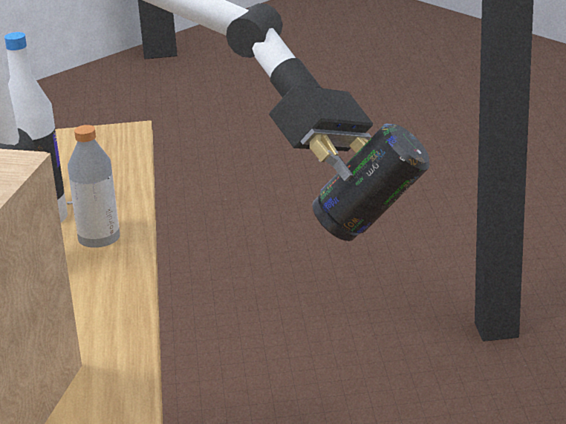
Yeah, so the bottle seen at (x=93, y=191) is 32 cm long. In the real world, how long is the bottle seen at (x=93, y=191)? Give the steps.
Actual span ≈ 32.0 cm (from the question)
So the length is 32.0 cm.
